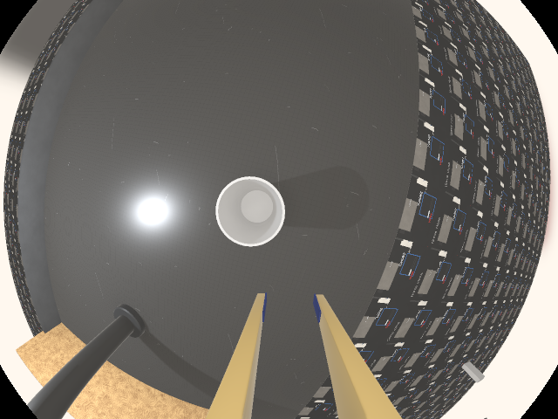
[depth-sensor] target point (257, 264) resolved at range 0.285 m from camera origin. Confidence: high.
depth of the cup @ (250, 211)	0.274 m
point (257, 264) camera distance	0.285 m
